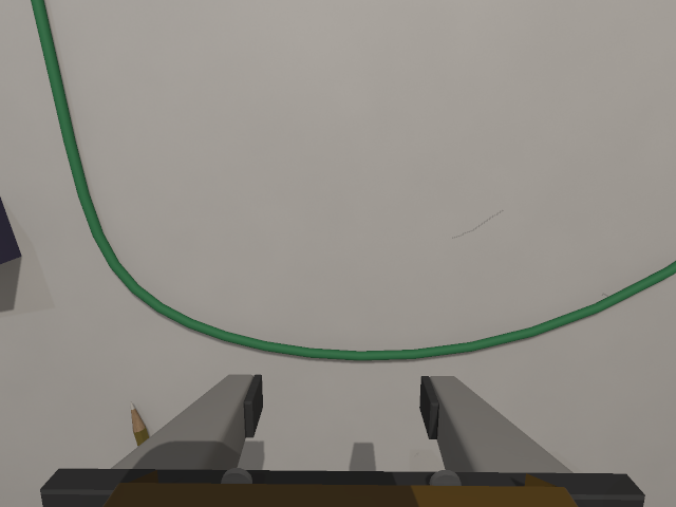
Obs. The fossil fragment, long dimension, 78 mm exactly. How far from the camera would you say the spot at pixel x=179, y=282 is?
roughly 216 mm
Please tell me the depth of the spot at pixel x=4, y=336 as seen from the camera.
roughly 220 mm
